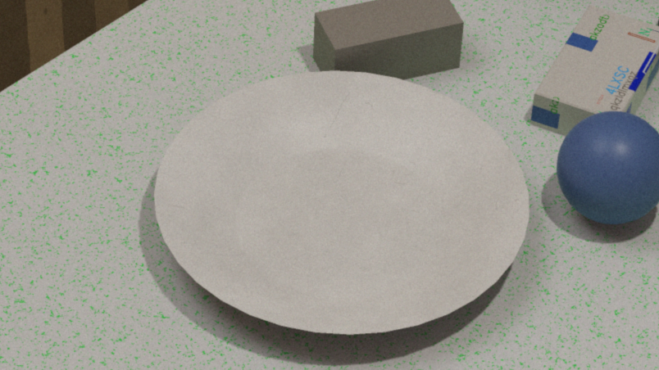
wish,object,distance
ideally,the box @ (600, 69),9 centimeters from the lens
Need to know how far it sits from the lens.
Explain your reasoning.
Physical span ≈ 5.0 cm
Opposite edges: (559, 53), (642, 100)
Span in pixels = √((642 - 559)² + (100 - 53)²) = 95 px
Focal length ≈ 2170 px
Distance = focal length · physical span / span in pixels = 2170 · 5.0 / 95 = 114.2 cm
